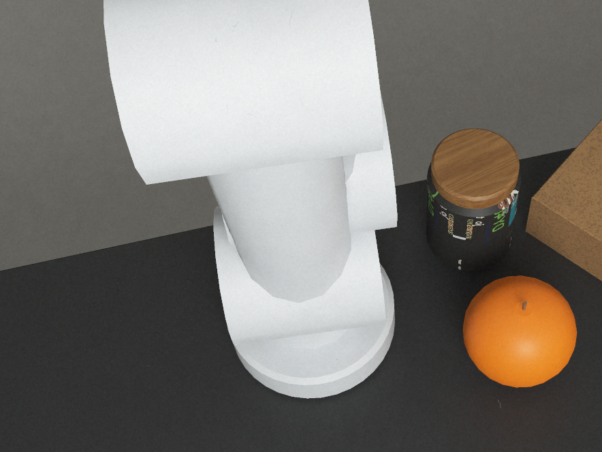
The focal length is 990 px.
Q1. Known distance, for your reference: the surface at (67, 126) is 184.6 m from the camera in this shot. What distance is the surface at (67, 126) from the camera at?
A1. About 184.6 centimeters, going by the photo. Is 184.6 m a typo?

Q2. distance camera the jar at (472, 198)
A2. Approximately 70.5 centimeters.

